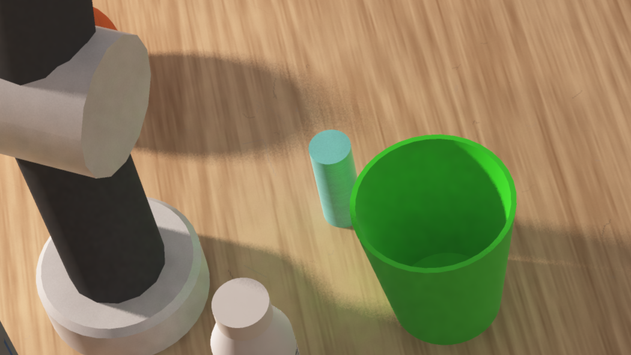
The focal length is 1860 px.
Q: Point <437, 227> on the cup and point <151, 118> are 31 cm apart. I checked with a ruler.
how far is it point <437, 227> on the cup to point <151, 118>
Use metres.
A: 0.31 m
